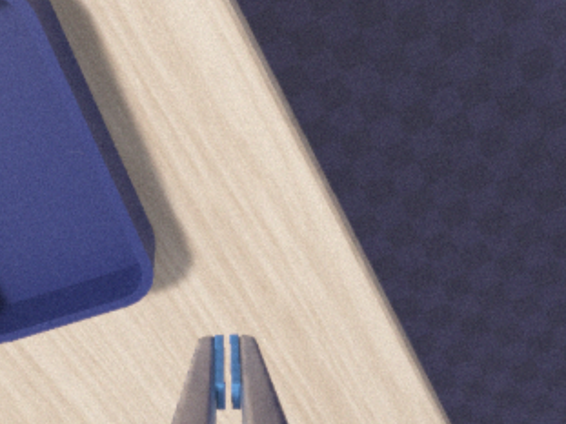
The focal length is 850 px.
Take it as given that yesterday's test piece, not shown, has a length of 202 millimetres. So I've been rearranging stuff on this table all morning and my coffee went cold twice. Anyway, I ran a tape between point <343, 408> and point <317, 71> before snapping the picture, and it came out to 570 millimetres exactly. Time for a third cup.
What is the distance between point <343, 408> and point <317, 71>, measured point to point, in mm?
570 millimetres
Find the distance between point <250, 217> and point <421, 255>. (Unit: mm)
724 millimetres
